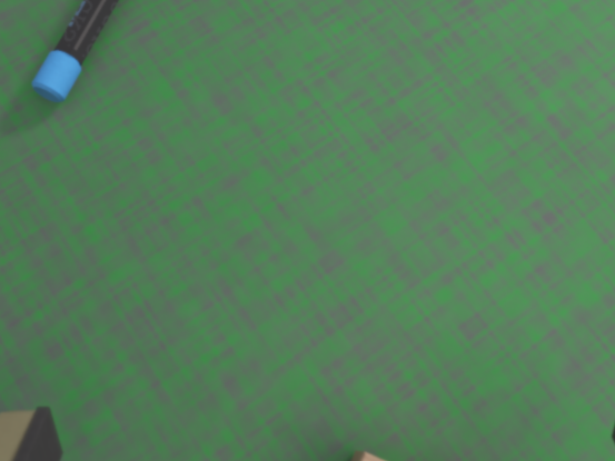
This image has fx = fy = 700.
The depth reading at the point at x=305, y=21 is 217 millimeters.
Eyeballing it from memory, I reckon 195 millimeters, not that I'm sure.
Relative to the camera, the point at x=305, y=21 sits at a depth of 217 millimeters.
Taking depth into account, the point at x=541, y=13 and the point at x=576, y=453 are 132 millimeters apart.
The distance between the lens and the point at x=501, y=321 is 189 millimeters.
